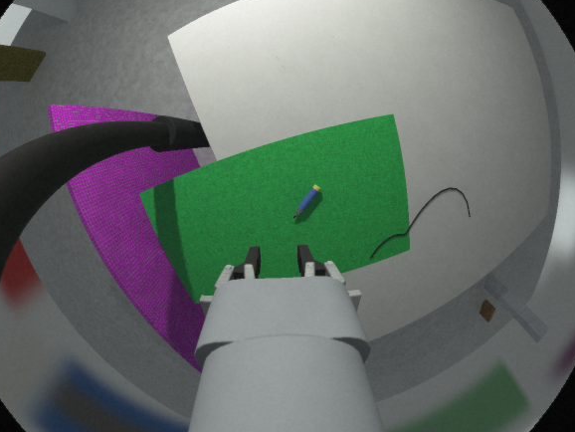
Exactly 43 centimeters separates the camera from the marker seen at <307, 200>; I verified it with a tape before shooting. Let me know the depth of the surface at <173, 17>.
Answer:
73.2 centimeters
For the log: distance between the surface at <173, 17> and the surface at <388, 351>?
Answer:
340.8 centimeters
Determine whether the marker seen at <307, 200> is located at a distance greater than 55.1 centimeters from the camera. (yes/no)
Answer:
No
